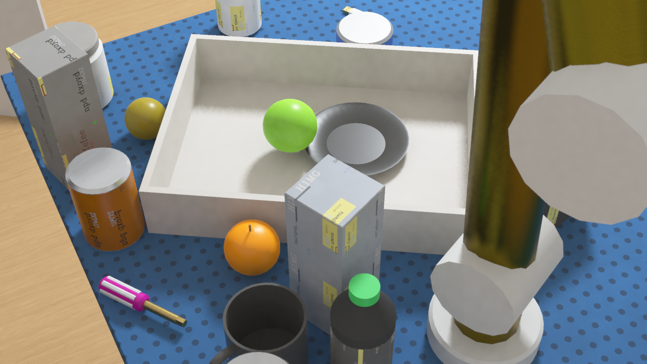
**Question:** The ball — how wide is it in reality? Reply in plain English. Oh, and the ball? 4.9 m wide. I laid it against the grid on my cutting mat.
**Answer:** About 4.9 cm, going by the photo. Is 4.9 m a typo?

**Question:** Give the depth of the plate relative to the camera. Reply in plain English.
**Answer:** Roughly 117.3 cm from the viewpoint.

